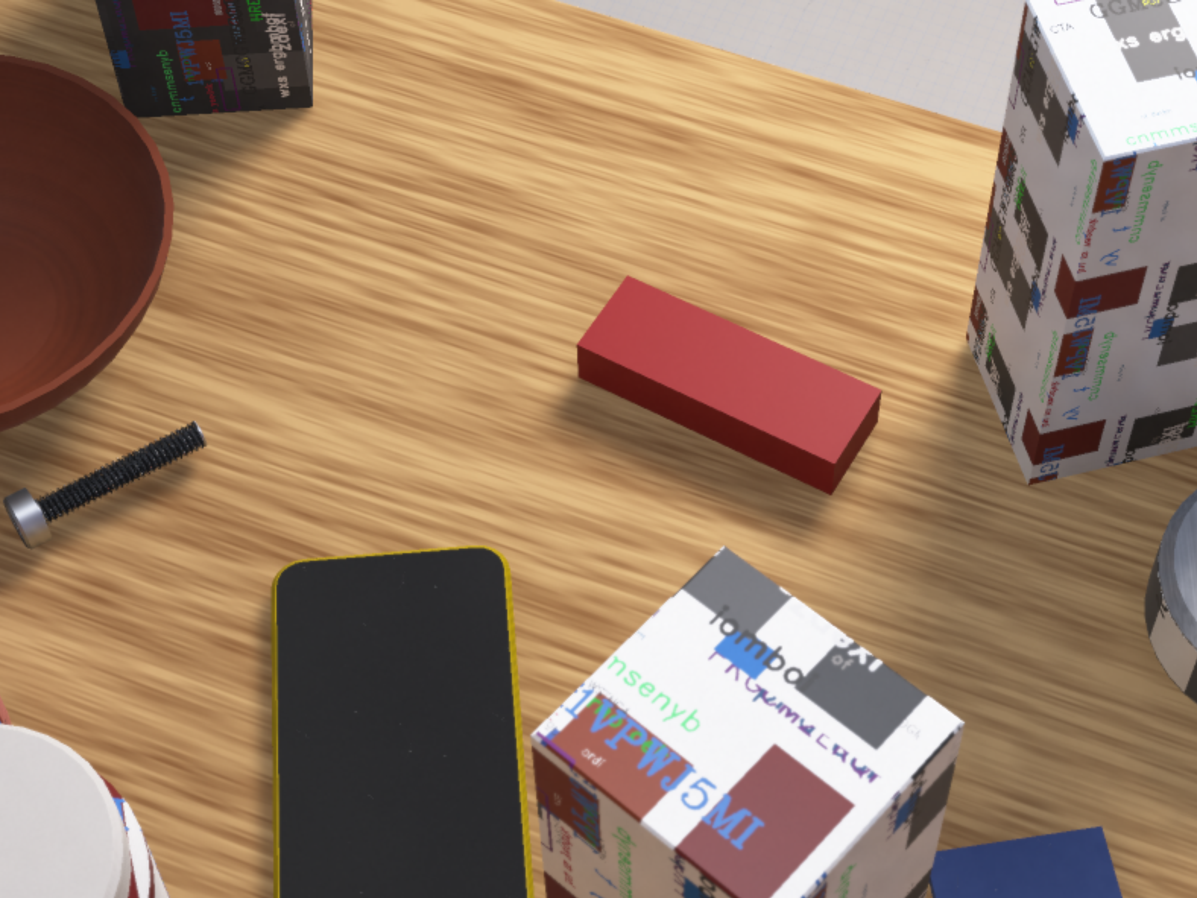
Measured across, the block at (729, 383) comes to 3.9 cm.
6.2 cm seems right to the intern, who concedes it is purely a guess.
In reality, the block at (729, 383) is 3.9 cm wide.
